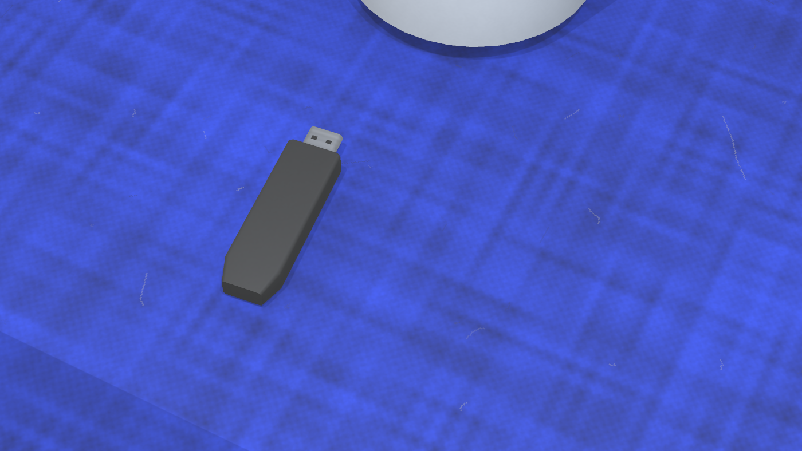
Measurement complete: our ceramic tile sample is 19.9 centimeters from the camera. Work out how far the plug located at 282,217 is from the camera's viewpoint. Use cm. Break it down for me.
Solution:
Actual size ≈ 1.4 cm
Endpoints: (256, 200), (311, 228)
Apparent size = √((311 − 256)² + (228 − 200)²) = 62 px
Focal length ≈ 1390 px
Distance = focal length × actual size ÷ apparent size = 1390 × 1.4 ÷ 62 = 31.4 cm
